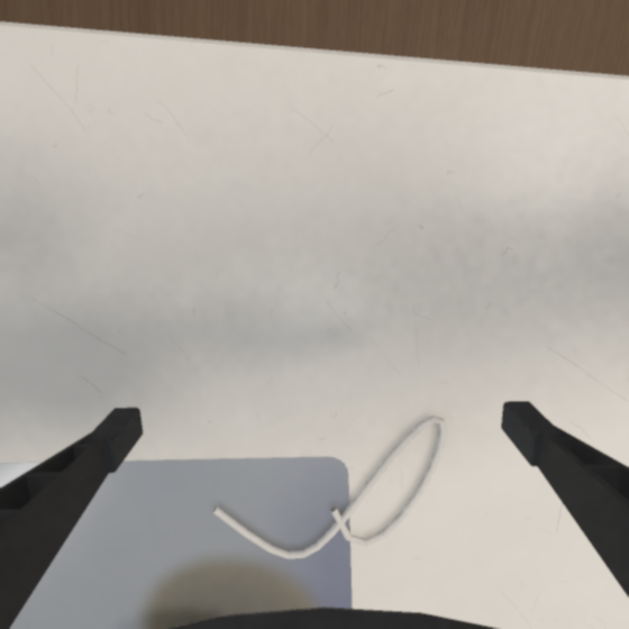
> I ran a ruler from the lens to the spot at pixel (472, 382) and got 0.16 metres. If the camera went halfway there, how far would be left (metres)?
It works out to 0.08 metres.
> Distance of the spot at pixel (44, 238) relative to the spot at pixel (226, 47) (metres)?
I get 0.087 metres.
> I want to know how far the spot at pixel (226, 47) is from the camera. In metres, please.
The camera is 0.135 metres from the spot at pixel (226, 47).
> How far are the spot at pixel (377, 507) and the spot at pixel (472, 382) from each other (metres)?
0.062 metres
